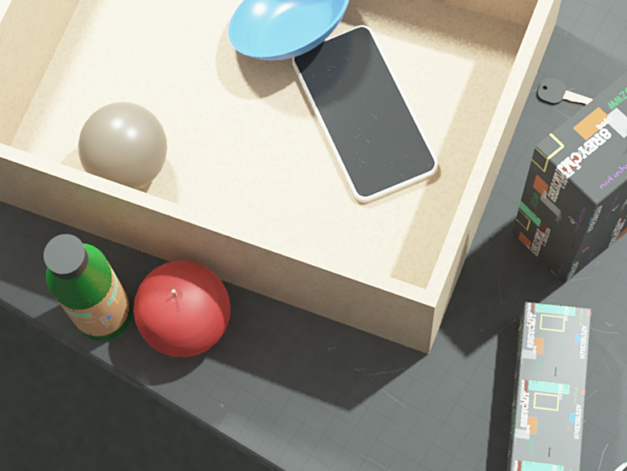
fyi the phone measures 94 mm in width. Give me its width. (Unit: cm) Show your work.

True size = 9.4 cm (from the question)
Answer: 9.4 cm
